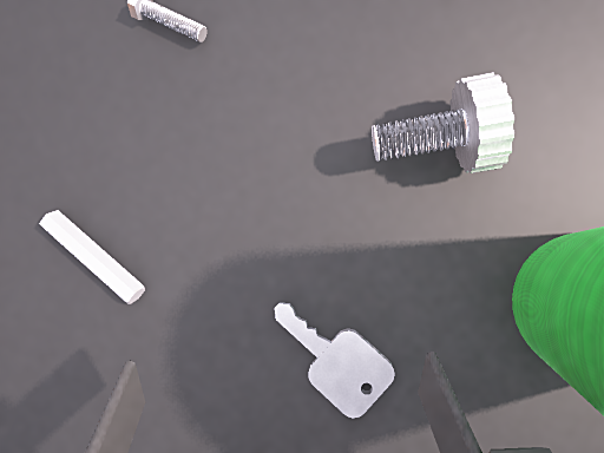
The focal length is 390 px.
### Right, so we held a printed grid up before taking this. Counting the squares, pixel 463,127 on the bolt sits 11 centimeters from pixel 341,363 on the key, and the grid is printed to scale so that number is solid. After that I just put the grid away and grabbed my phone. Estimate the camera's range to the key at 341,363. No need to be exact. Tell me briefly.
Depth: 17 centimeters.

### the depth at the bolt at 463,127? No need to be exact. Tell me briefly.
The camera is 15 centimeters from the bolt at 463,127.

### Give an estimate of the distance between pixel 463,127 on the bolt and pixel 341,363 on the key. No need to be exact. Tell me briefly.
I get 11 centimeters.

